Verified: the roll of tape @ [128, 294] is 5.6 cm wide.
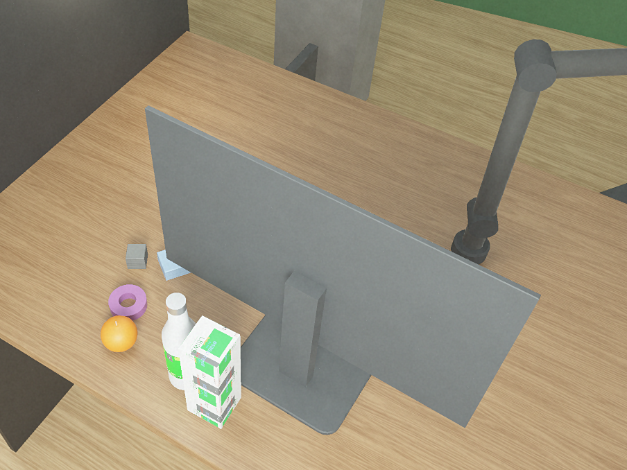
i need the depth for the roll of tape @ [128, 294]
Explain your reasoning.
Real size = 5.6 cm (given)
Edges: (110, 297), (146, 306)
Apparent size = √((146 − 110)² + (306 − 297)²) = 37 px
Focal length ≈ 710 px
Distance = focal length × real size ÷ apparent size = 710 × 5.6 ÷ 37 = 107.5 cm
